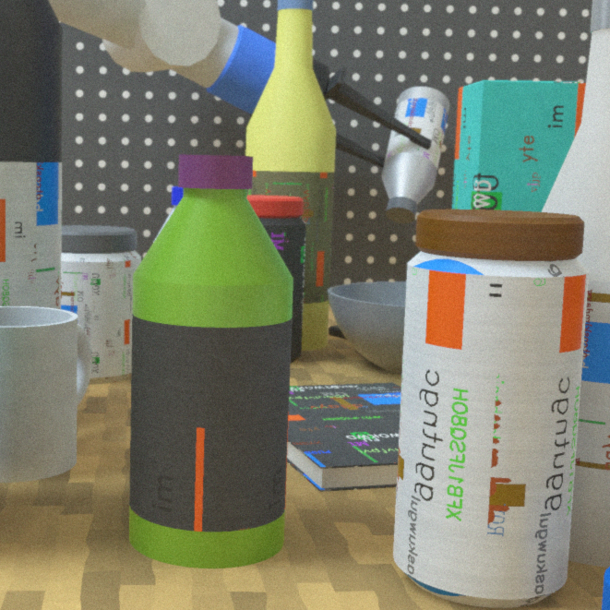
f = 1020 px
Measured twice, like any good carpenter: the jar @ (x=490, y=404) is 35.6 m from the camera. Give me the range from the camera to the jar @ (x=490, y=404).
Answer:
It looks closer to 35.6 cm, so I'd double-check that 35.6 m.
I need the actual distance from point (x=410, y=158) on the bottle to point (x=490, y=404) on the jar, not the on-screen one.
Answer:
The distance is about 71.4 cm.
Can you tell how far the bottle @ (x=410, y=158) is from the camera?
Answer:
It's roughly 103.8 cm from the lens.
